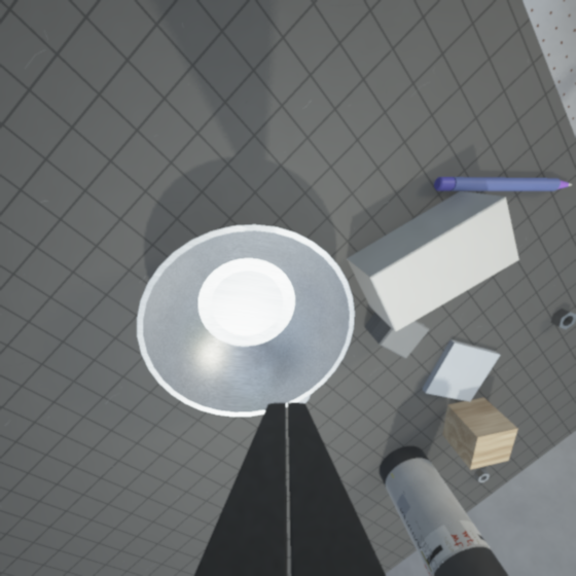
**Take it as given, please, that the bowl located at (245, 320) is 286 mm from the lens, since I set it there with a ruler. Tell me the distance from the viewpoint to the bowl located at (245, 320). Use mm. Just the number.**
286

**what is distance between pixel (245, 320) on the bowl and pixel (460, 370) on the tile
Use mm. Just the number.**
256

